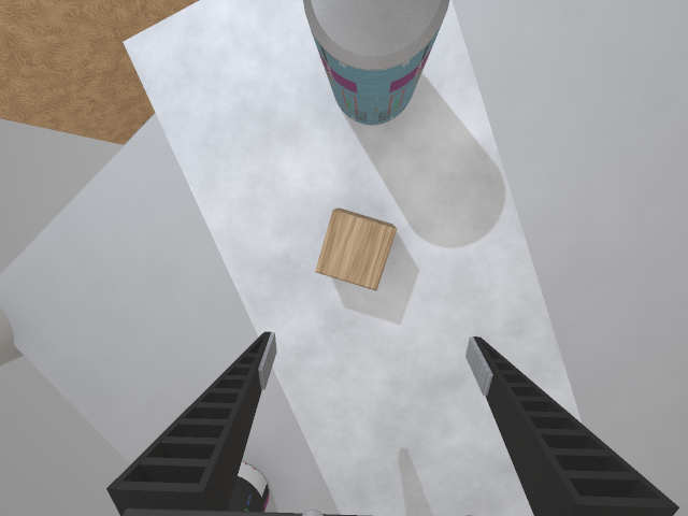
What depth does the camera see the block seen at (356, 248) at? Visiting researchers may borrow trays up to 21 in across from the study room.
9 in

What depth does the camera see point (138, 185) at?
11 in

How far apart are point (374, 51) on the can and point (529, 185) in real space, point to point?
7 in

